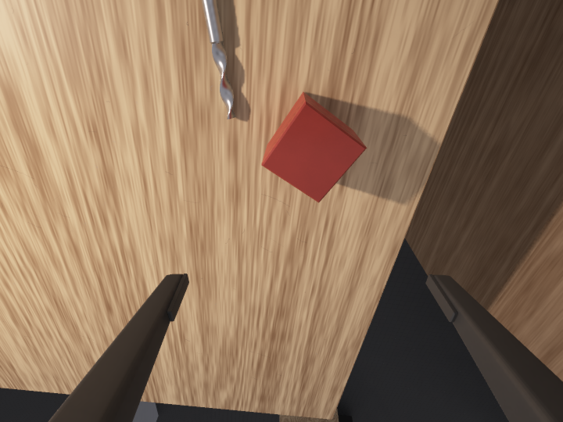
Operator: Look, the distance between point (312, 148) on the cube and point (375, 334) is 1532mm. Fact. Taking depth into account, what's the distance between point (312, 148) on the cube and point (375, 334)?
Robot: Straight line: 1532mm.
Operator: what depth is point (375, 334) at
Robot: That's 1437mm.
